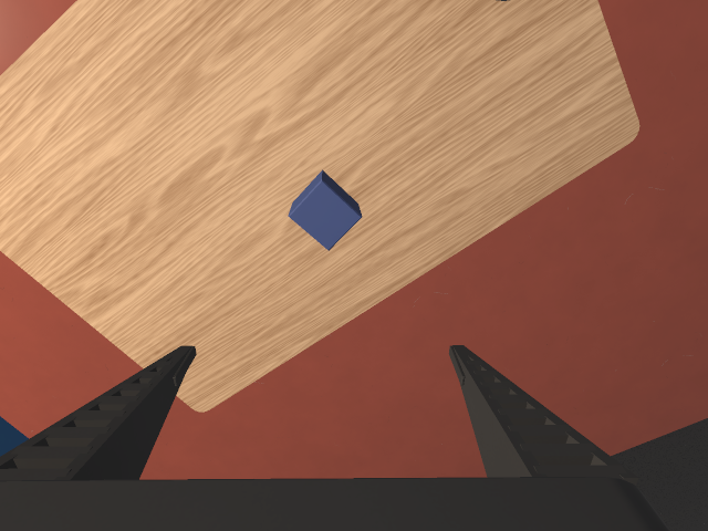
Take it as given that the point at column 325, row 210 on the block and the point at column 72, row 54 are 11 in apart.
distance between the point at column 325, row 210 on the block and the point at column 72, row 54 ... 11 in
